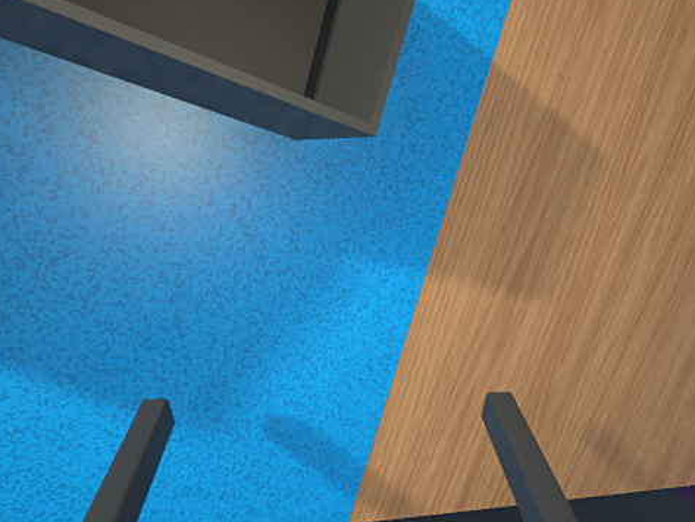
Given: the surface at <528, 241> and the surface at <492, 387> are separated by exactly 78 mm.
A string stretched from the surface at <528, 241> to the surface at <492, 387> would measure 78 mm.
